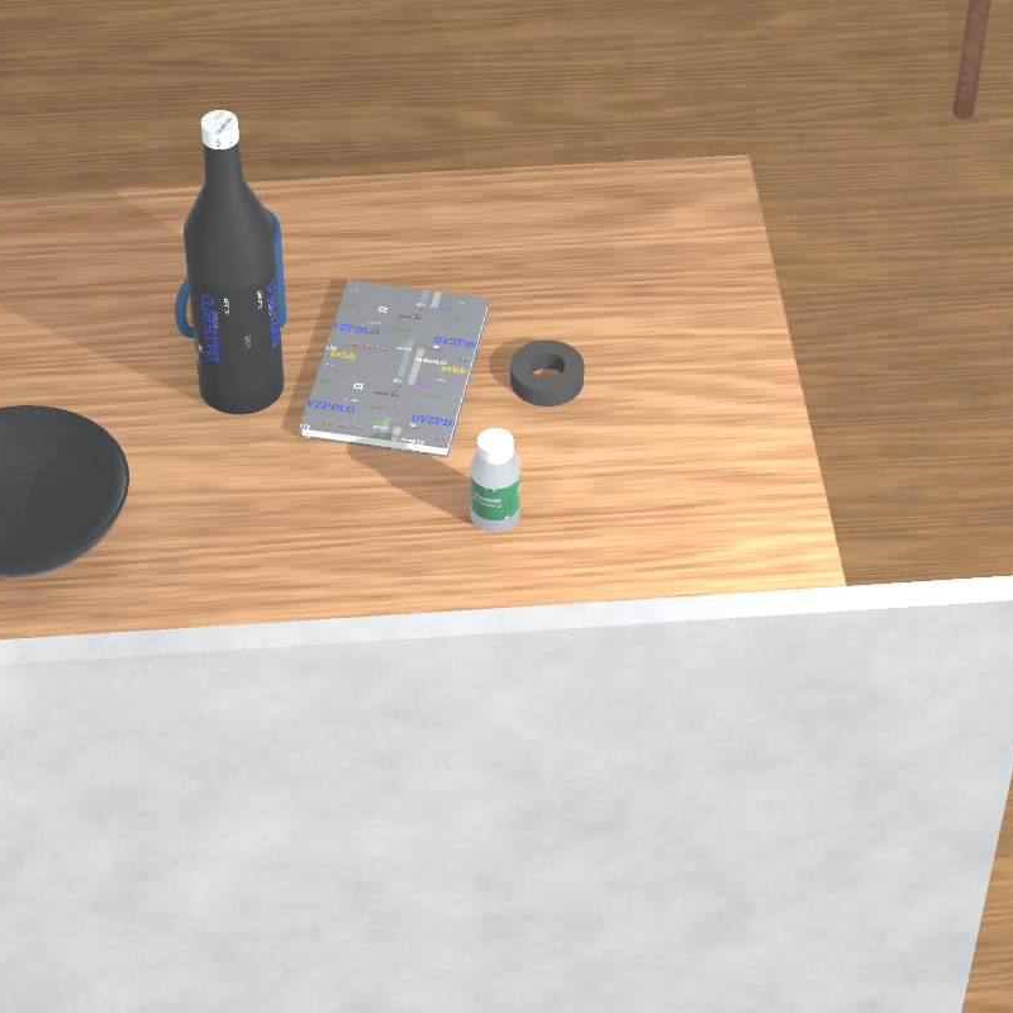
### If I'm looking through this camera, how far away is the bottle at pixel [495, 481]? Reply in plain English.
The distance from the camera to the bottle at pixel [495, 481] is 2.44 m.

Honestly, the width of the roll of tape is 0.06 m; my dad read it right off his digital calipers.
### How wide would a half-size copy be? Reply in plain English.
That would be 0.03 m.

